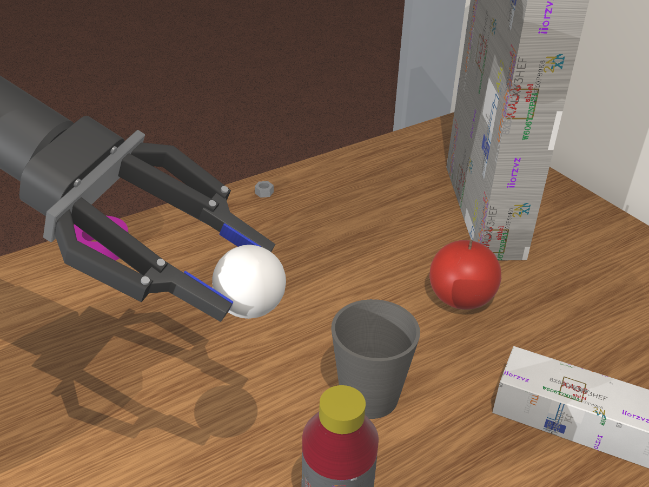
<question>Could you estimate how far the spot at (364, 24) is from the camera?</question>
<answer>Approximately 348.4cm.</answer>
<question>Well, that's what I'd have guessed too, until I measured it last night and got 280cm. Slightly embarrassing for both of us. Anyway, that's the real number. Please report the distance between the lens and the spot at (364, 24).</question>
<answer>The depth is 280cm.</answer>
